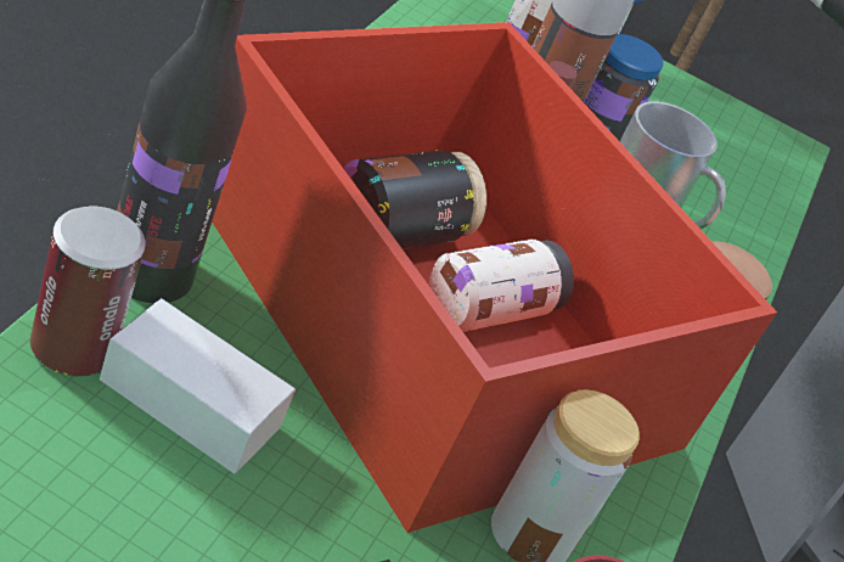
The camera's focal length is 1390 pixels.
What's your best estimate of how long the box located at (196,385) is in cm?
13.8 cm.
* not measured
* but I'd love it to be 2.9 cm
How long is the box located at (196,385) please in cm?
13.8 cm.
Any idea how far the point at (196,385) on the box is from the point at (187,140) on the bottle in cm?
18.2 cm.
